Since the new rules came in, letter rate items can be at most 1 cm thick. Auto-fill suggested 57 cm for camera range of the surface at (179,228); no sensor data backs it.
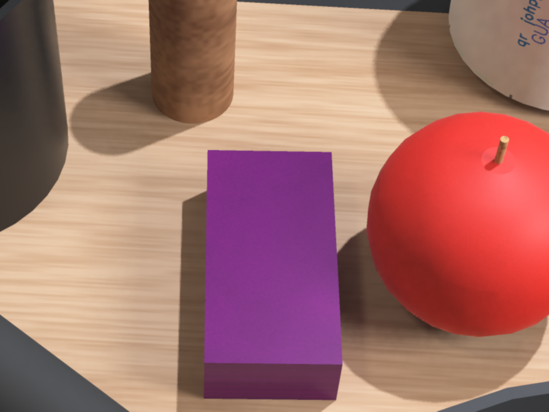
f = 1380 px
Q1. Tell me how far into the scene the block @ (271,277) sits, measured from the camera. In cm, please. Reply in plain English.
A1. Seen from the camera, the block @ (271,277) lies at a depth of 43.7 centimeters.

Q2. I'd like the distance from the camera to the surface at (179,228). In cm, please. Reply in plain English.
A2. The surface at (179,228) is at a depth of 47.4 centimeters.

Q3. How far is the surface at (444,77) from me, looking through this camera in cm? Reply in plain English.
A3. The surface at (444,77) sits 52 centimeters from the camera.

